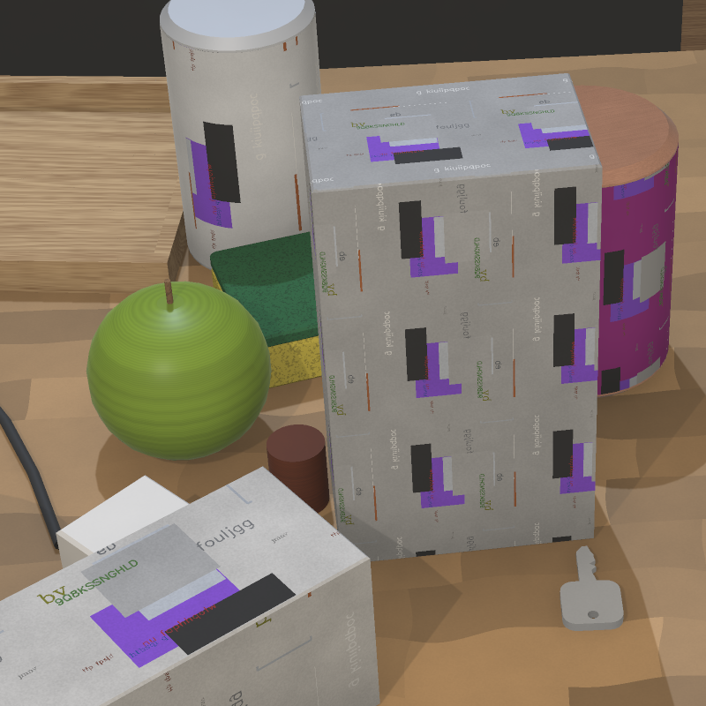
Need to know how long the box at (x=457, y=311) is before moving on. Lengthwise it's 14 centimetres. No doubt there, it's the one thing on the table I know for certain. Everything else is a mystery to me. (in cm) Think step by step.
Actual size ≈ 14.0 cm (given)
So the length is 14.0 cm.
